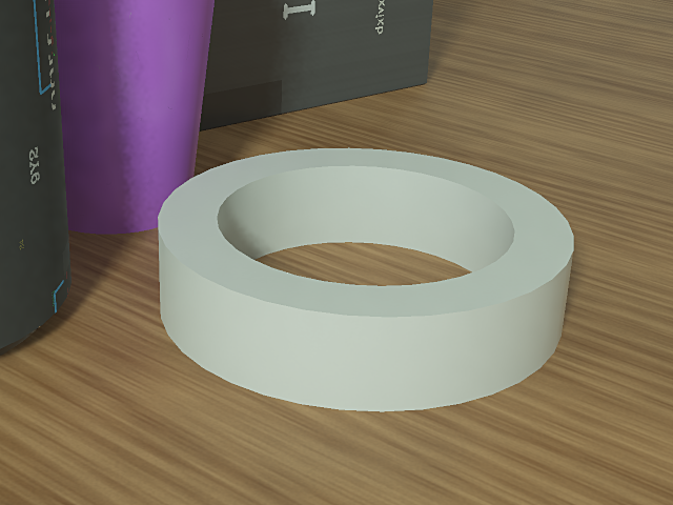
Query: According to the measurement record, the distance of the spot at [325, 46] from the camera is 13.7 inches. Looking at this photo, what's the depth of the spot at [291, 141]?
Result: approx. 12.8 inches
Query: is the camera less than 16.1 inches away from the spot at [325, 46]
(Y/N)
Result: Y
